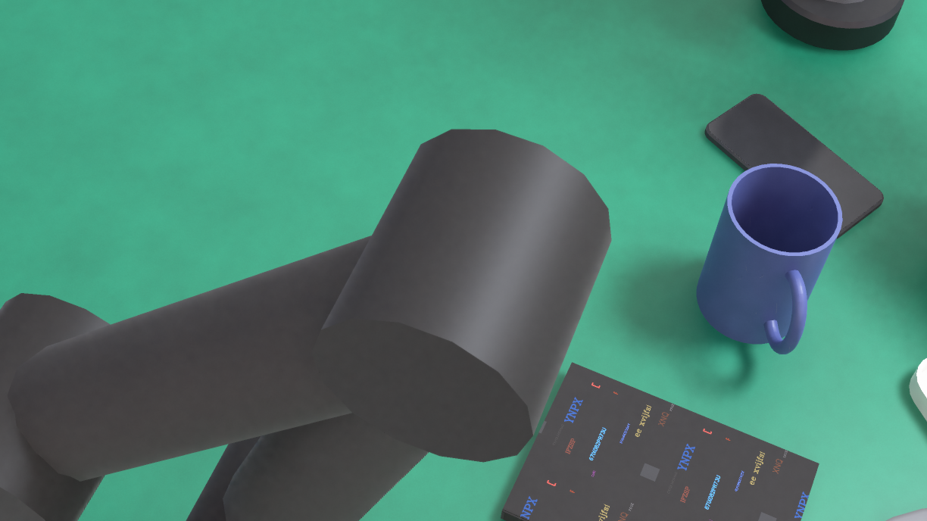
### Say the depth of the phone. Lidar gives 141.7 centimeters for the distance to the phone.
141.7 centimeters

